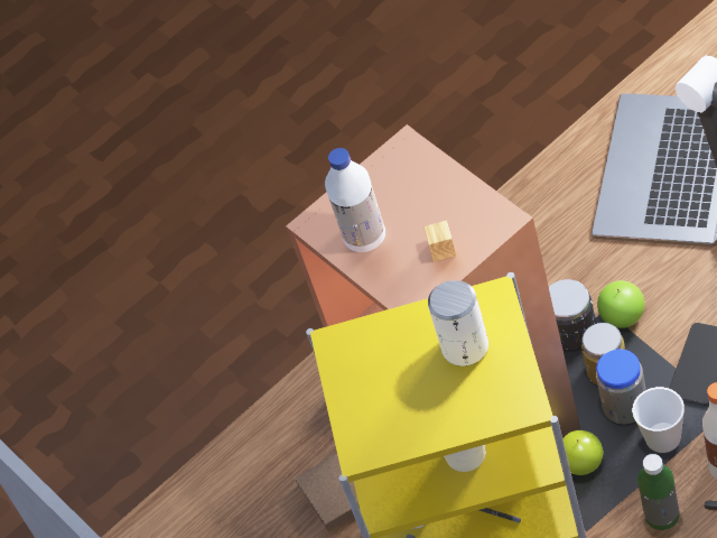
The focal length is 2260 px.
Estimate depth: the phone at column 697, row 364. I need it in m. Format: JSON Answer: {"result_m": 3.83}
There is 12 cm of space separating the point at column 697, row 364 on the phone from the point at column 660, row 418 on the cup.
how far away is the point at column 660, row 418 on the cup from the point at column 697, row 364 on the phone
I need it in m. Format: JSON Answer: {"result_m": 0.12}
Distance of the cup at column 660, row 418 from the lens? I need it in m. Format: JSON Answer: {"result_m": 3.63}
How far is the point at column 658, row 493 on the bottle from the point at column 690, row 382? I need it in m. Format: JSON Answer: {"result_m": 0.29}
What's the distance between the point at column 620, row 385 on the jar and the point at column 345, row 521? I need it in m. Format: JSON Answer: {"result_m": 0.5}
